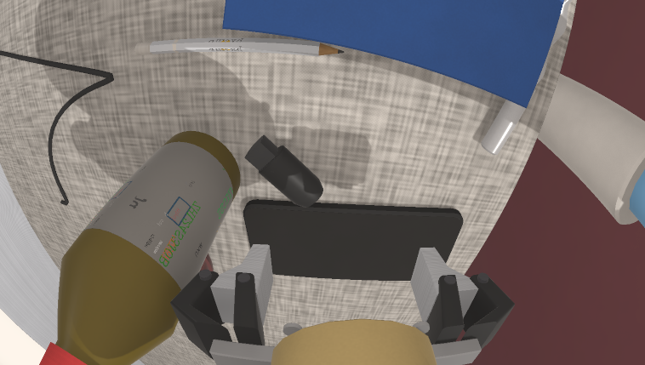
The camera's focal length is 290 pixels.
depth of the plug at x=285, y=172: 149 millimeters
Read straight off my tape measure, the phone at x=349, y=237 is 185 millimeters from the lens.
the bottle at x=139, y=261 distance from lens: 85 millimeters
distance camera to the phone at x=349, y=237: 185 millimeters
